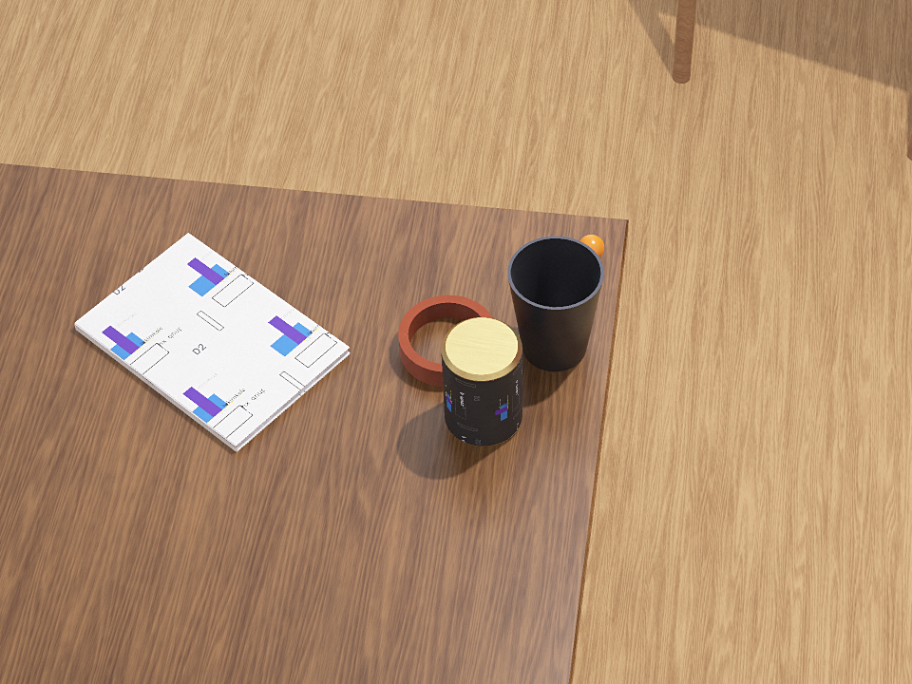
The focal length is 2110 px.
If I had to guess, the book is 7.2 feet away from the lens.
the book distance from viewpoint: 6.8 feet
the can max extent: 0.4 feet
